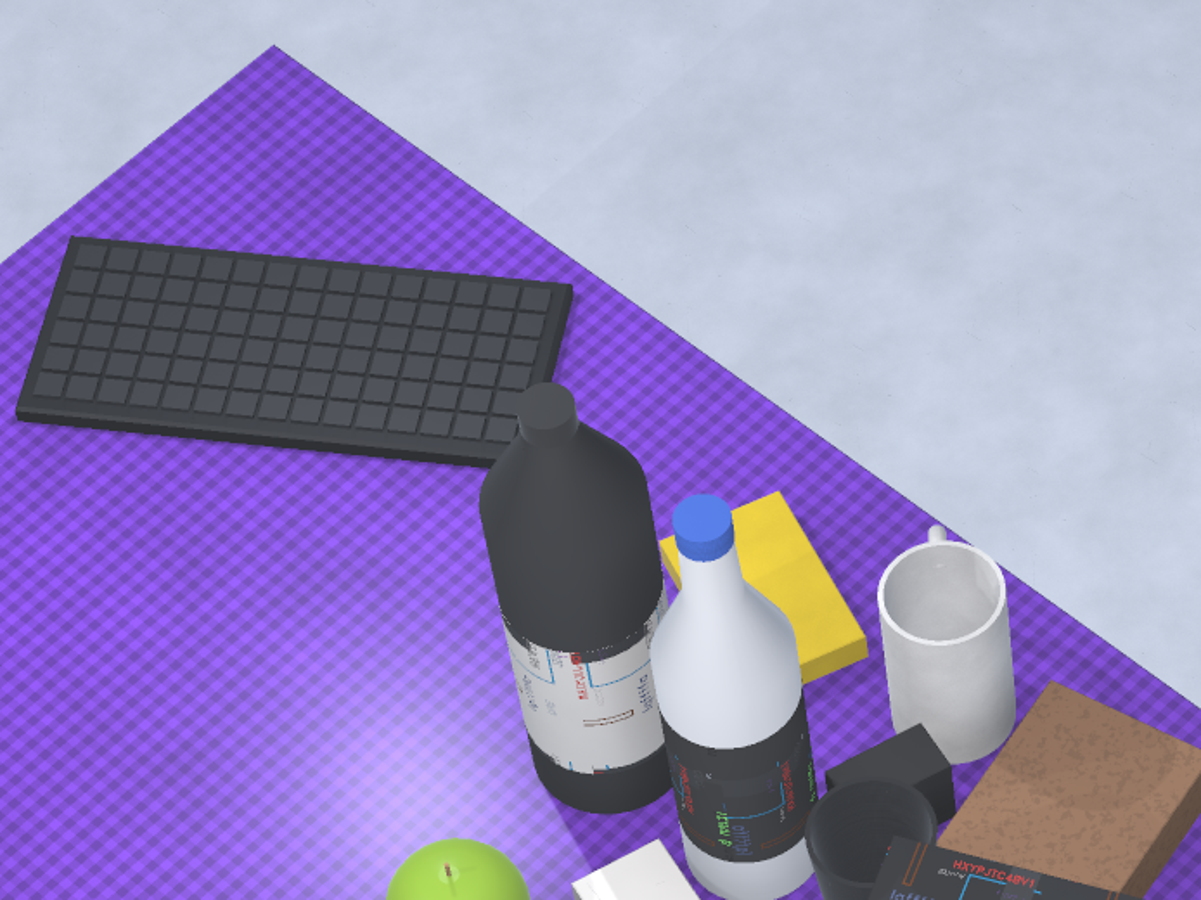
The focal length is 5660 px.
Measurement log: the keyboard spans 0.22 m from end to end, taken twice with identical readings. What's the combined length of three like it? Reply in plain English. That would be 0.66 m.
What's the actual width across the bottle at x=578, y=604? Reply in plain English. The bottle at x=578, y=604 measures 0.06 m across.
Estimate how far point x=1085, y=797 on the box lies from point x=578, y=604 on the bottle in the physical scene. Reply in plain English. In the real scene, point x=578, y=604 on the bottle and point x=1085, y=797 on the box are separated by 0.22 m, point to point.
